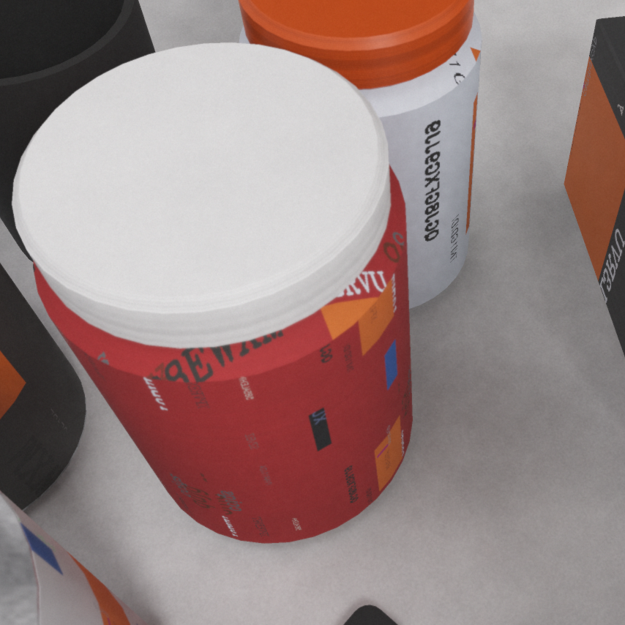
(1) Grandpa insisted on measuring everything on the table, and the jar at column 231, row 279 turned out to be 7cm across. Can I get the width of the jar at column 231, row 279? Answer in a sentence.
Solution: Width-wise, the jar at column 231, row 279 comes in at 7cm.
